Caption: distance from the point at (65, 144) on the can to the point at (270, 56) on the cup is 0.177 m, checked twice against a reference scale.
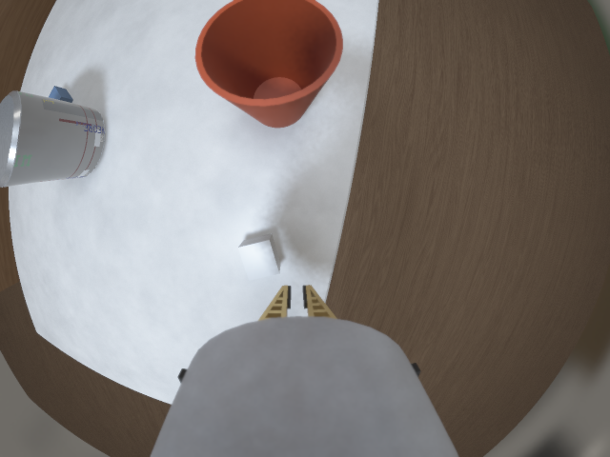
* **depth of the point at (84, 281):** 0.195 m.
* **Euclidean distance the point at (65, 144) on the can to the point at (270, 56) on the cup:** 0.177 m.
